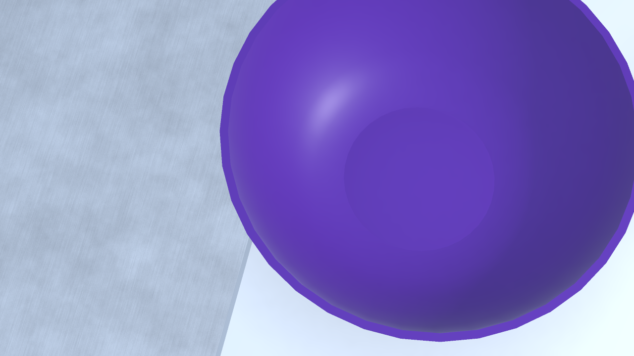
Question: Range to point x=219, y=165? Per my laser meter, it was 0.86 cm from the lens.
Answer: It looks closer to 143.2 cm, so I'd double-check that 0.86 cm.

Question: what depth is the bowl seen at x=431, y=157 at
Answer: Roughly 49.8 cm.

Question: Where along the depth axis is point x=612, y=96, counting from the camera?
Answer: Roughly 45.9 cm.

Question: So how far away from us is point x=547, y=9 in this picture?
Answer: Roughly 46.9 cm.

